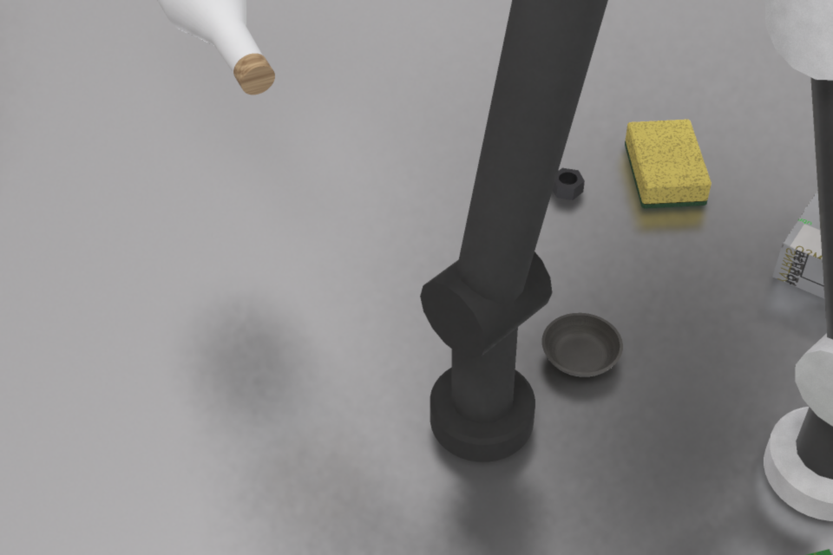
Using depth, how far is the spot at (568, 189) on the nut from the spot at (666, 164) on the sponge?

11.1 cm

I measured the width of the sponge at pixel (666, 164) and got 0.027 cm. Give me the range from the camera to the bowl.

111.6 cm

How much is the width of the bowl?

7.7 cm

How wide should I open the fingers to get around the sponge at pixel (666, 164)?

I think there's been a mix-up: it looks like 8 cm, not 0.027 cm.

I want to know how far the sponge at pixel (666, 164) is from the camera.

125 cm

